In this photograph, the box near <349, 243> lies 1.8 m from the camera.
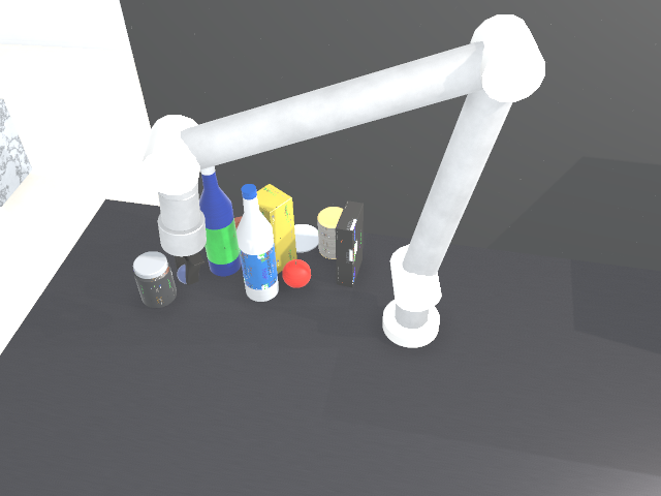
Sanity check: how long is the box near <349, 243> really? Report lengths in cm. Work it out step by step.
Depth ≈ 180.0 cm, as given
Edges: (349, 200), (349, 286)
Span in pixels = 286 − 200 = 86 px
Focal length ≈ 680 px
Physical span = depth × span in pixels / focal length = 180.0 × 86 / 680 = 22.8 cm
